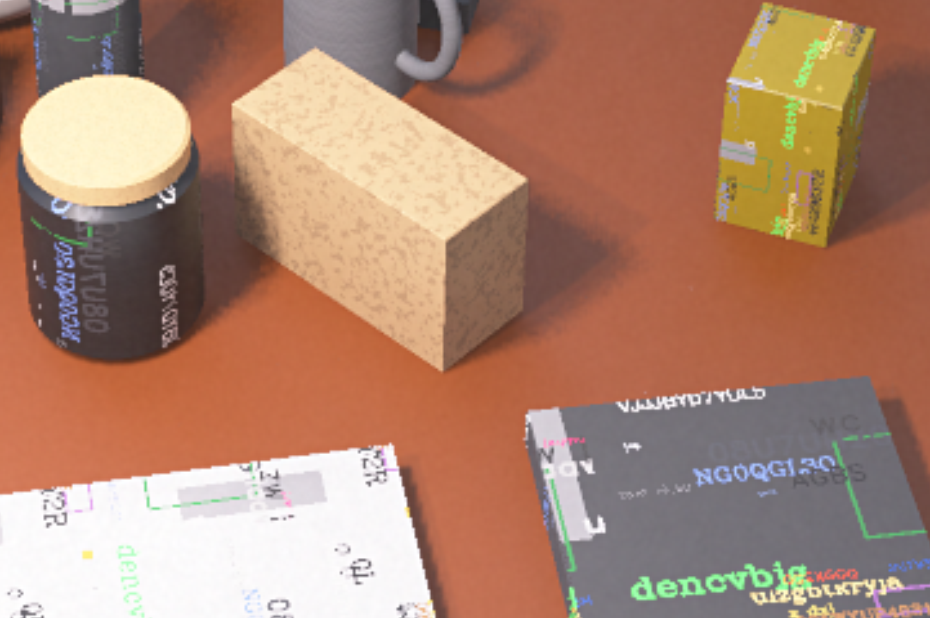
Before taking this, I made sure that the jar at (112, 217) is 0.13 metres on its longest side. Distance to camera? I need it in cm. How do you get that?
True size = 13.0 cm (your figure)
Endpoints: (104, 75), (116, 356)
Apparent size = √((116 − 104)² + (356 − 75)²) = 281 px
Focal length ≈ 3230 px
Distance from the camera = focal length × true size ÷ apparent size = 3230 × 13.0 ÷ 281 = 149.4 cm
